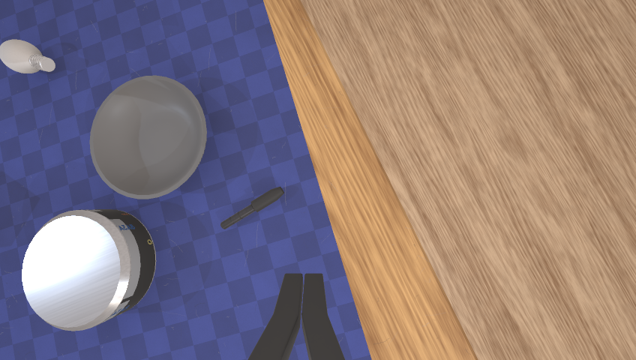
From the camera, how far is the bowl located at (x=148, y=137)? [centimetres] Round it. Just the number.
24

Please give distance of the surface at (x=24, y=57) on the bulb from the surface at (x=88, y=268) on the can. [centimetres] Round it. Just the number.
19

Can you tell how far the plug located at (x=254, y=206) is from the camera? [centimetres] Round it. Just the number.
21

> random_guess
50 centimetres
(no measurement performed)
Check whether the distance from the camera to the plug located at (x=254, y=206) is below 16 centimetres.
No.

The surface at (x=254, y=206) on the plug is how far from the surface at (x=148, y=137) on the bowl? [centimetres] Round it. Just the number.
11

